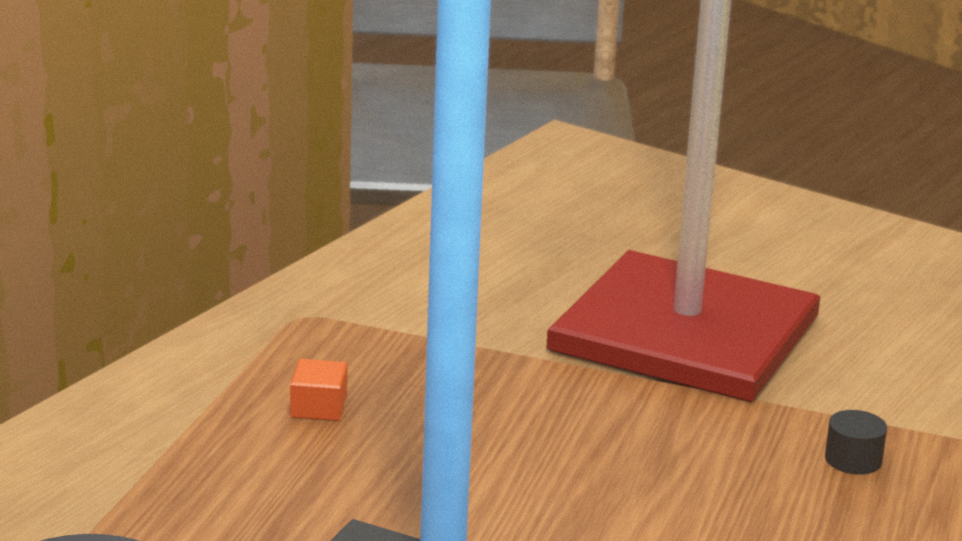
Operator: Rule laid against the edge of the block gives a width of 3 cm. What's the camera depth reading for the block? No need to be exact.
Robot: 110 cm
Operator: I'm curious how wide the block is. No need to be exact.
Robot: 3 cm
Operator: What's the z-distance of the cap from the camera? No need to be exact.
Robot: 108 cm
